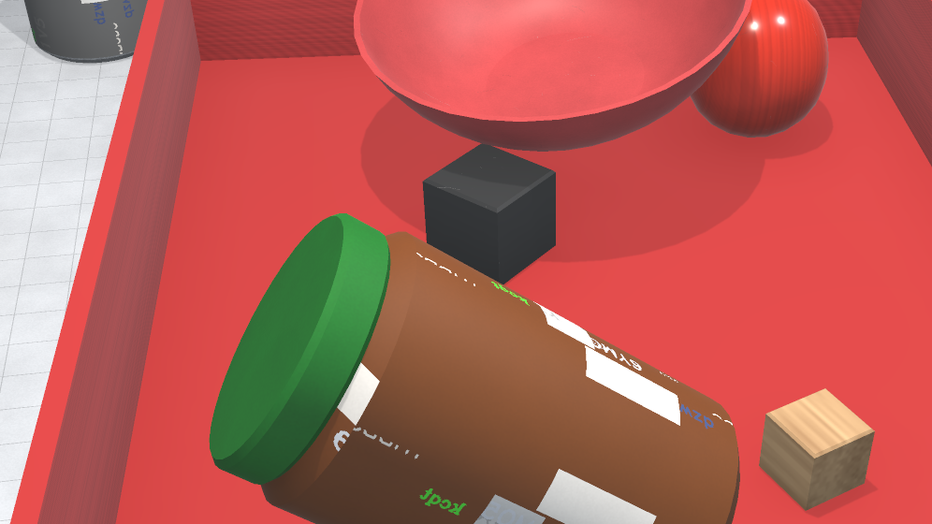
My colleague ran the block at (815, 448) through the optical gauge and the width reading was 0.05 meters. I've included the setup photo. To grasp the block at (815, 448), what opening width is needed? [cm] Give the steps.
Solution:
True size = 5.0 cm (your figure)
So the width is 5.0 cm.
